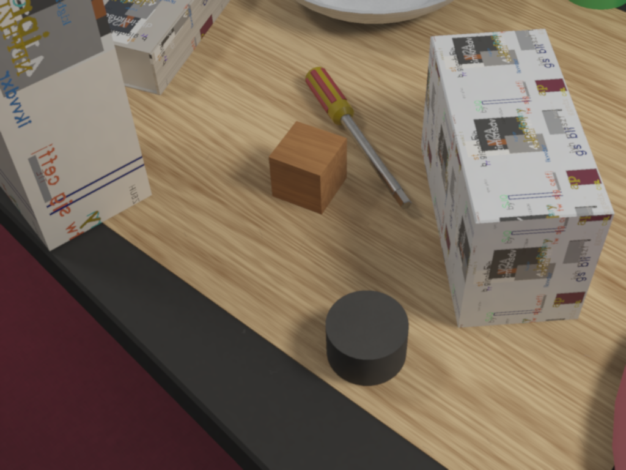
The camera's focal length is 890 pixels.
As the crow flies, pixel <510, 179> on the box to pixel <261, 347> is 14.6 cm.
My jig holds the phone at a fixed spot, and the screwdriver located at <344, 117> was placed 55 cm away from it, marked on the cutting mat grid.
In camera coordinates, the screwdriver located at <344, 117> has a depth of 55 cm.
